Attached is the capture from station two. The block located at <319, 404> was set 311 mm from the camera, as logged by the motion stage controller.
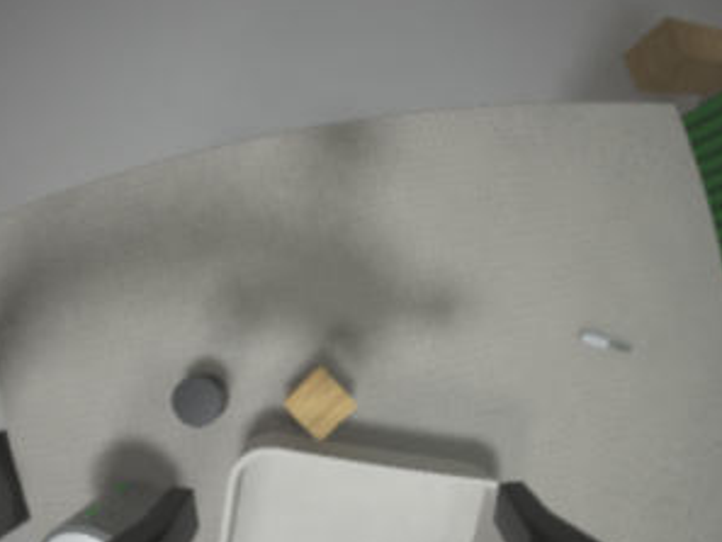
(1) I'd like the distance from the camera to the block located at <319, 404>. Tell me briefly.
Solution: 311 mm, as you mentioned.
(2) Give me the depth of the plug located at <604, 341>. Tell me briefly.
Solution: 372 mm from the camera.
